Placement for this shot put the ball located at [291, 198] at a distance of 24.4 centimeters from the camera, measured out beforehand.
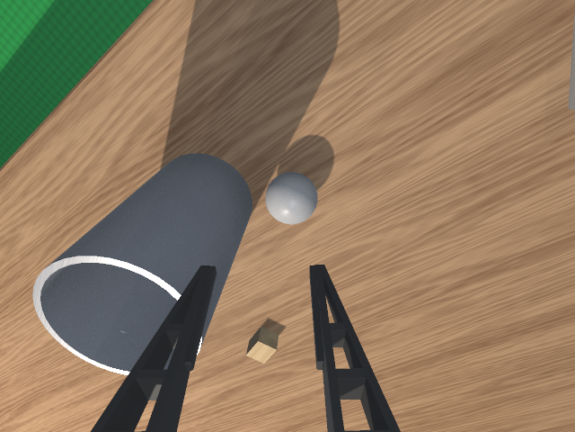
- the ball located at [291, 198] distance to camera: 24.4 centimeters
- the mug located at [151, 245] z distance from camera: 16.4 centimeters
